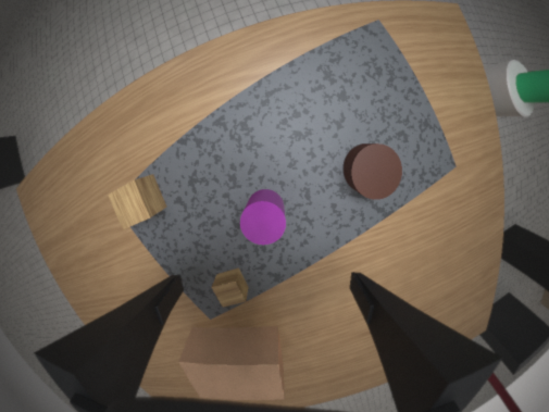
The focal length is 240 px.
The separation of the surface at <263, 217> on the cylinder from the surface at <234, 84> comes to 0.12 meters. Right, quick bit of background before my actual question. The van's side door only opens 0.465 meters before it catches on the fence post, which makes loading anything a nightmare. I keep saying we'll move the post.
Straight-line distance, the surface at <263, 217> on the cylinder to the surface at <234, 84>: 0.12 meters.
